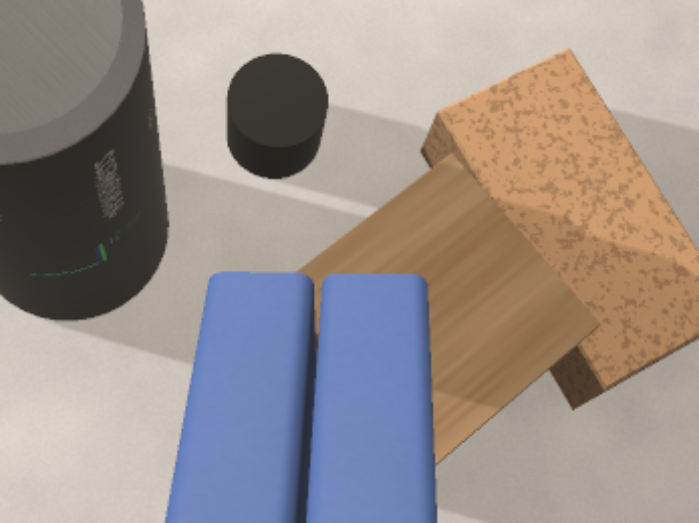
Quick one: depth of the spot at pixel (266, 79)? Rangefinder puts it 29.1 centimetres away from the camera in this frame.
29.1 centimetres
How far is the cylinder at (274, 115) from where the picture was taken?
28.9 centimetres
